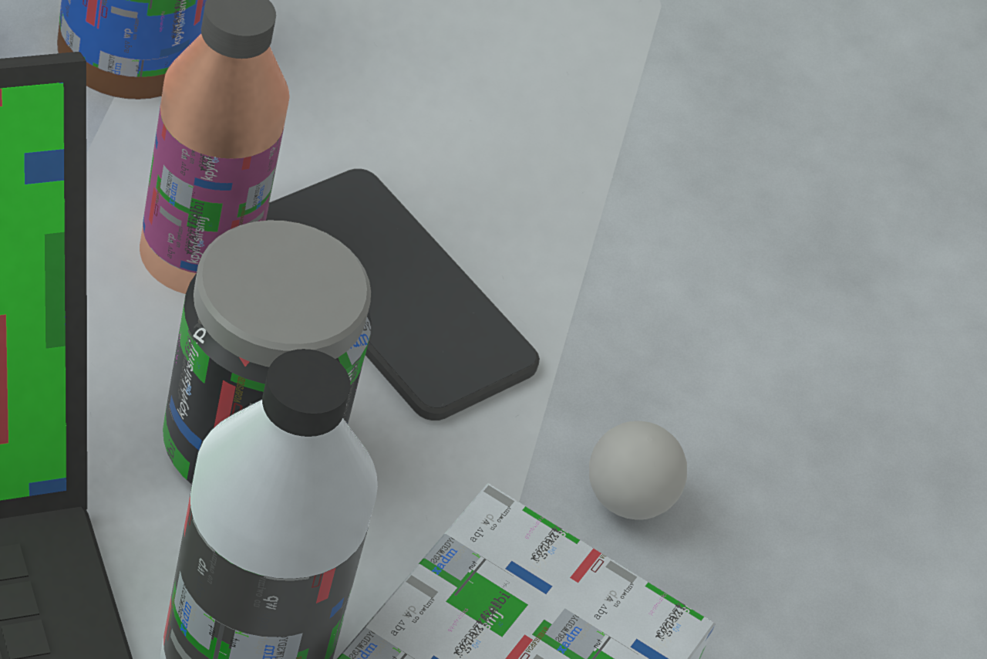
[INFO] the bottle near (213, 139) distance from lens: 115.2cm
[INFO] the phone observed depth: 123.9cm
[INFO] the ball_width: 4.2cm
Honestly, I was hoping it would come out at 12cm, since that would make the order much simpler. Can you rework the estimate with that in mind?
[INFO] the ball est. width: 4.2cm
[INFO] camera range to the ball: 115.9cm
